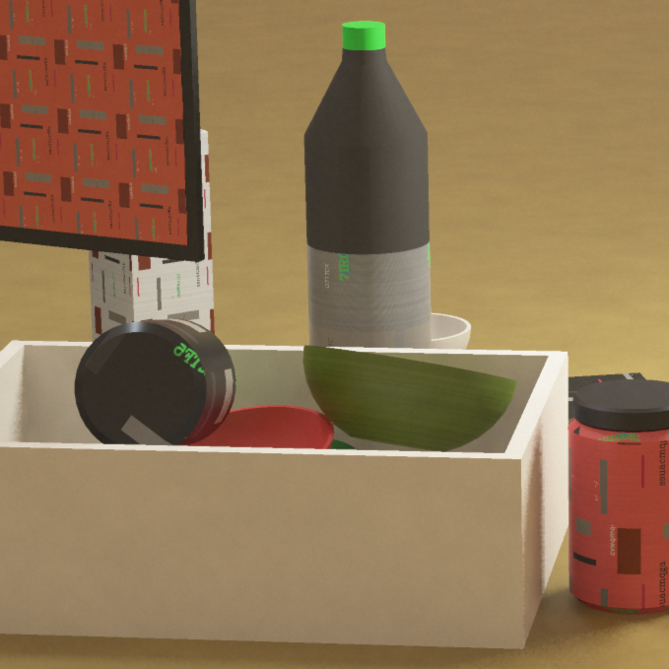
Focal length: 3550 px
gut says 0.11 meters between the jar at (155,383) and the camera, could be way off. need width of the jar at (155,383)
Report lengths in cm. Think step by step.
Distance ≈ 219.1 cm
Opposite edges: (155, 319), (155, 444)
Size in the image = 444 - 319 = 125 px
Actual size = distance * size in the image / focal length = 219.1 * 125 / 3550 = 7.7 cm
